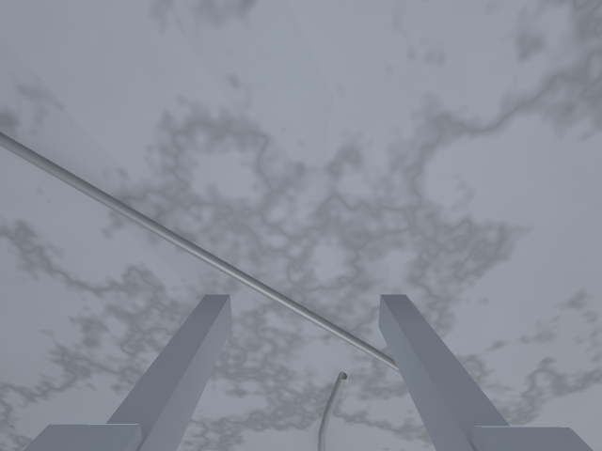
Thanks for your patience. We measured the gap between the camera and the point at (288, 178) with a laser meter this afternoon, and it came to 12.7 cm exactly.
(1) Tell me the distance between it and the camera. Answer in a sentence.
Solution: The camera sees the point at (288, 178) at a depth of 12.7 cm.
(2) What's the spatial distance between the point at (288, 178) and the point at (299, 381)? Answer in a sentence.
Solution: The vector from the point at (288, 178) to the point at (299, 381) has a length of 15.1 cm.
